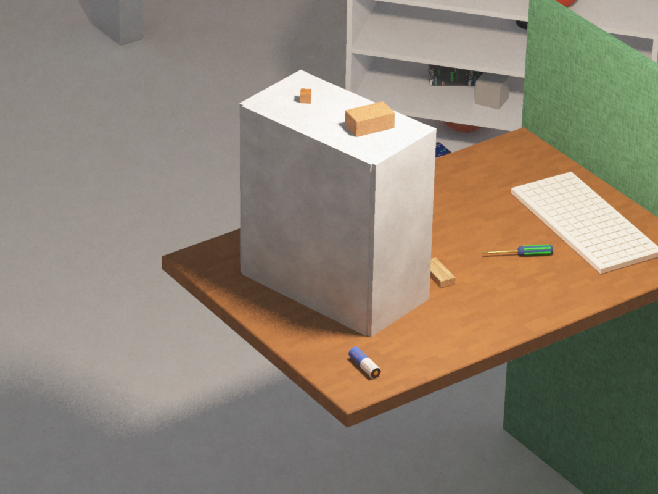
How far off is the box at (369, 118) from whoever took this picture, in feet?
Approx. 14.5 ft
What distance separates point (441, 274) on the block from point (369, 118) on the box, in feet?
Approx. 1.3 ft
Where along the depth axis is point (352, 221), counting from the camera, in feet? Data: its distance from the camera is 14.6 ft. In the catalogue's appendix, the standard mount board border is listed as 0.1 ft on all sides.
14.6 ft
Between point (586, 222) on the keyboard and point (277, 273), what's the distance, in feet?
Approx. 1.9 ft
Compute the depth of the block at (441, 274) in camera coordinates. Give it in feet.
Approx. 15.4 ft
